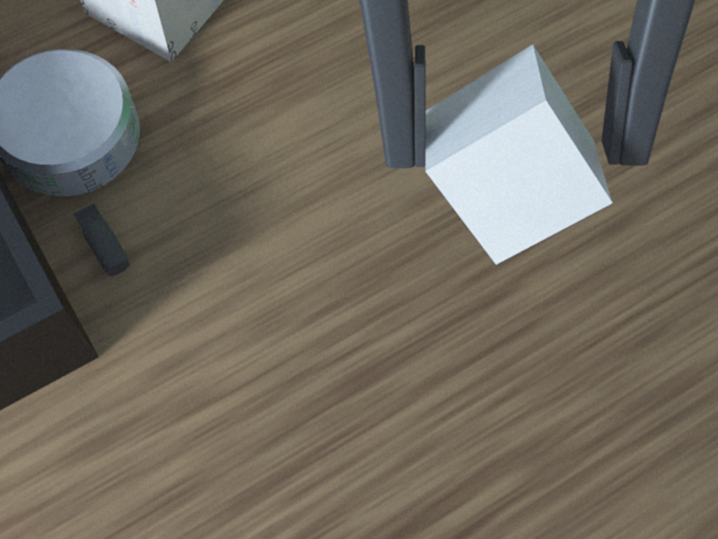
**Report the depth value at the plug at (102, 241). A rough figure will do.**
22 inches

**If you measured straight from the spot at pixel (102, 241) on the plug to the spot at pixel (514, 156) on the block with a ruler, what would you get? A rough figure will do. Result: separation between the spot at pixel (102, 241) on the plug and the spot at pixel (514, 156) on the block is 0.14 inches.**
I think there's been a mix-up: it looks like 15 inches, not 0.14 inches.

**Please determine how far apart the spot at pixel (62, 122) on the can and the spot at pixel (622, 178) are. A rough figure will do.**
13 inches

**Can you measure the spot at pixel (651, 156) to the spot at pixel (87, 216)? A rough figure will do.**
13 inches

